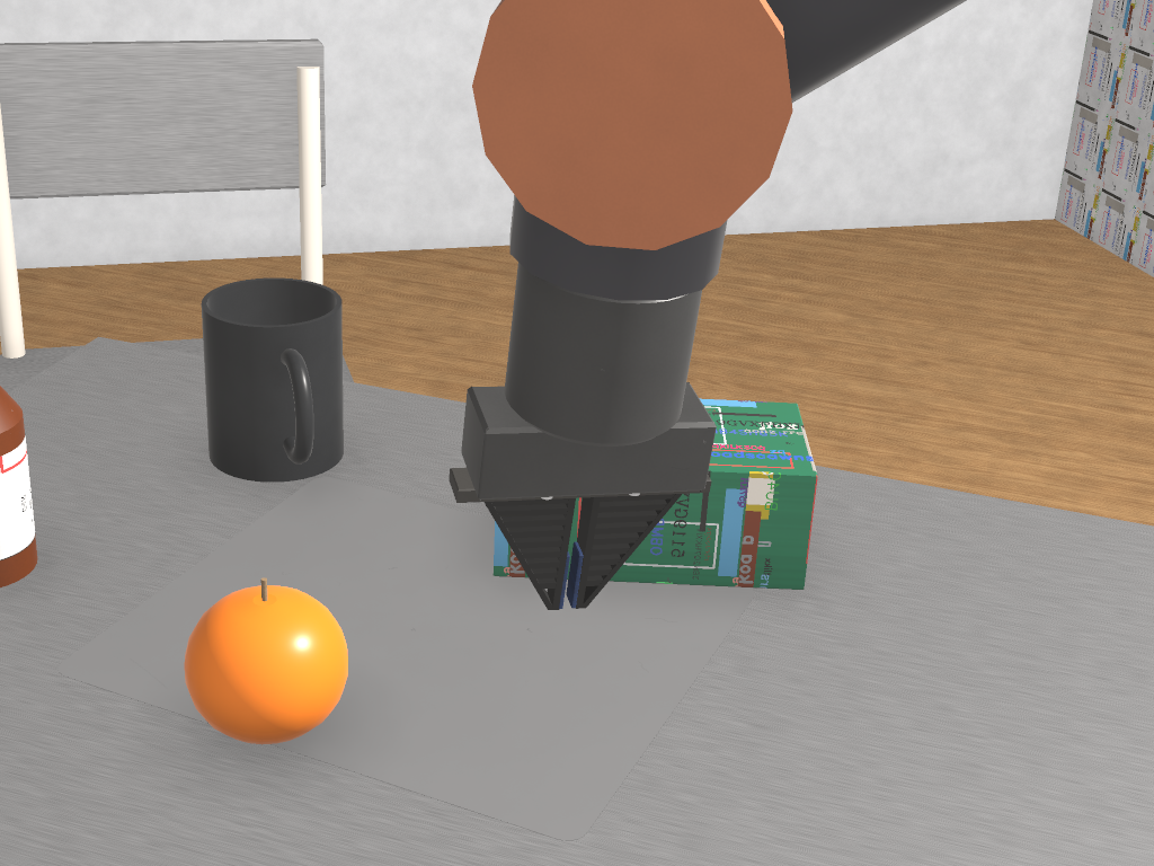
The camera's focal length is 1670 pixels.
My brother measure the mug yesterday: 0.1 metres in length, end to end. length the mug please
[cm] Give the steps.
Physical span ~ 10.0 cm (given)
No estimate is needed, so the answer is 10.0 cm.
